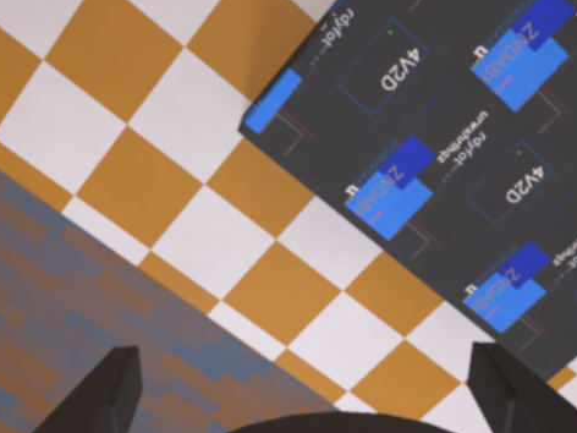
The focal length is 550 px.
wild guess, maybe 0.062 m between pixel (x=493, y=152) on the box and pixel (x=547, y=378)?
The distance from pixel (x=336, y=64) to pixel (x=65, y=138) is 0.126 m.
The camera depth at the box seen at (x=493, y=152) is 0.209 m.
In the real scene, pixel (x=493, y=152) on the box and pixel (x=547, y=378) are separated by 0.11 m, point to point.
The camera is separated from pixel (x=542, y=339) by 0.239 m.
